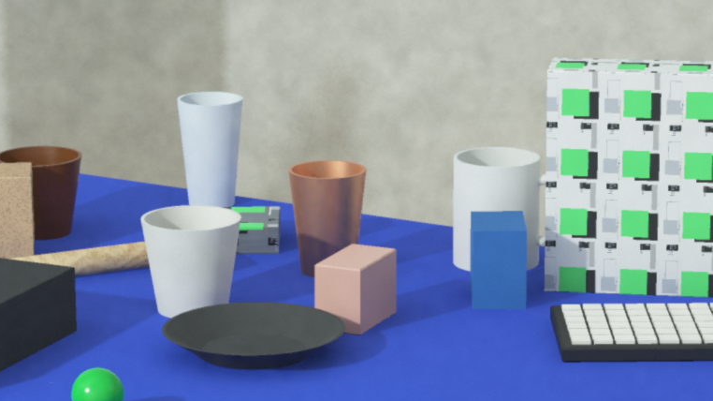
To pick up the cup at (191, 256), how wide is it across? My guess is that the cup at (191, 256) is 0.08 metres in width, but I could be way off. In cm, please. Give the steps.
Distance: about 266.5 cm
Opposite edges: (150, 265), (236, 249)
Size in pixels = sqrt((236 - 150)^2 + (265 - 249)^2) = 87 px
Focal length: about 2940 px
Real size = distance * size in pixels / focal length = 266.5 * 87 / 2940 = 7.9 cm
